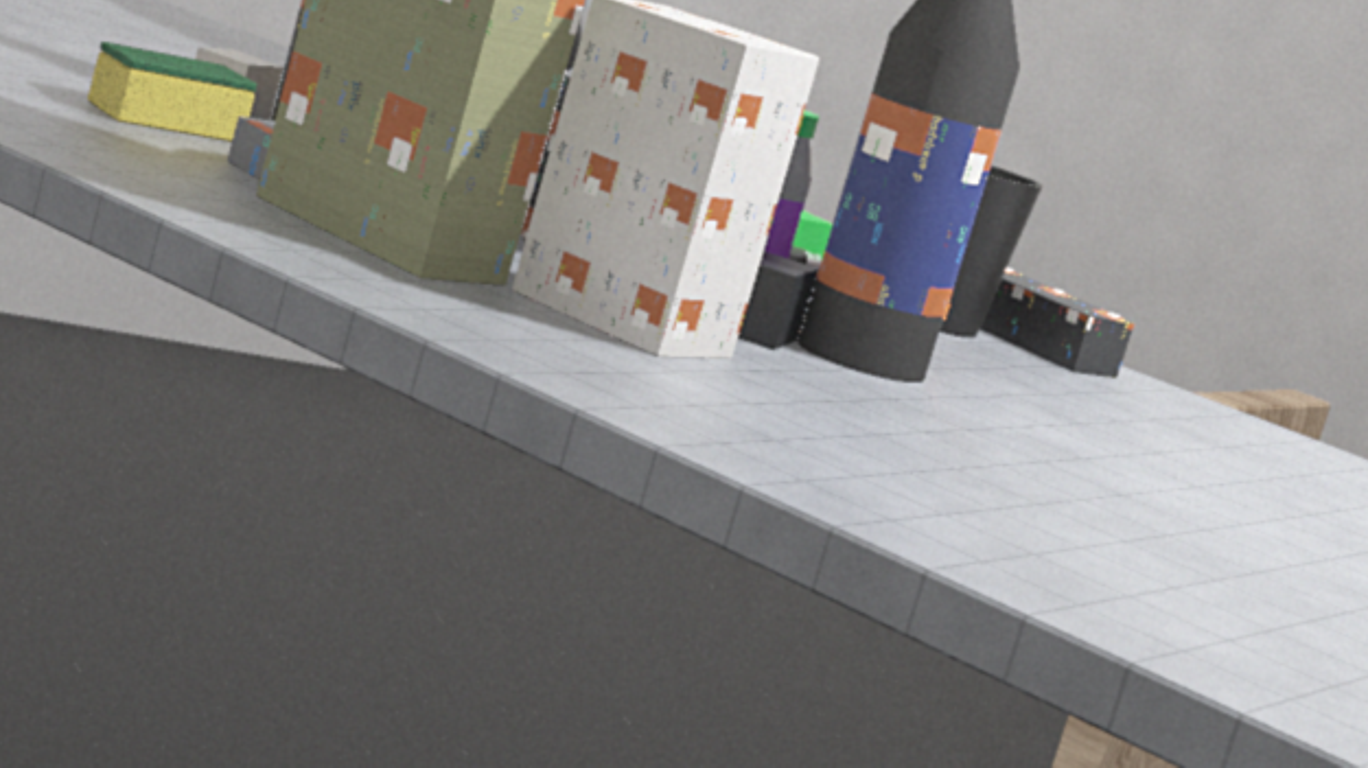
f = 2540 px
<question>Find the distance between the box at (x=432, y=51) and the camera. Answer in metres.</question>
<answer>roughly 1.35 meters</answer>
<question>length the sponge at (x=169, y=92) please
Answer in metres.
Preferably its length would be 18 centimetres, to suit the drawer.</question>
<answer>roughly 0.1 meters</answer>
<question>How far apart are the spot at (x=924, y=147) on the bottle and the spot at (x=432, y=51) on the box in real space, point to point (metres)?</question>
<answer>roughly 0.28 meters</answer>
